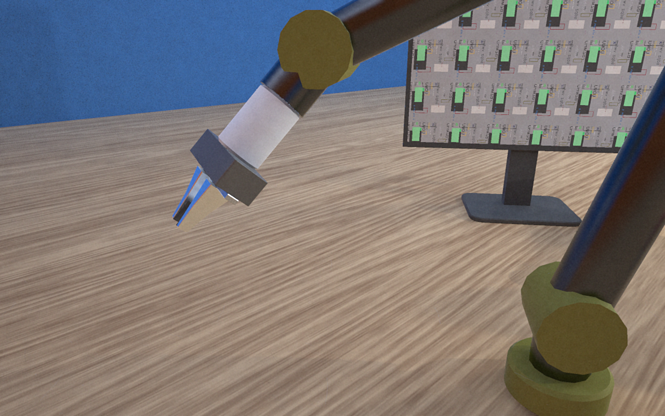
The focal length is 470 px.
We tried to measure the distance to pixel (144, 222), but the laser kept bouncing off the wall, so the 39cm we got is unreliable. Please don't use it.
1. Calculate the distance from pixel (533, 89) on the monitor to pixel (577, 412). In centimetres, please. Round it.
Around 67cm.
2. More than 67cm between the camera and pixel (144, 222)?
Yes.
